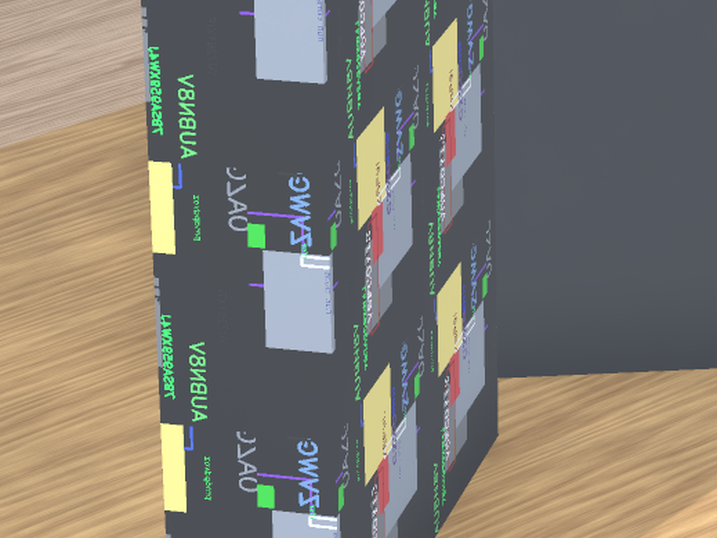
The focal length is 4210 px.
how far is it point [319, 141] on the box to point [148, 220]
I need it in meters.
0.4 meters.
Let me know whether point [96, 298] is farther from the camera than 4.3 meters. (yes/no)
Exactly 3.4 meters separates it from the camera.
No.
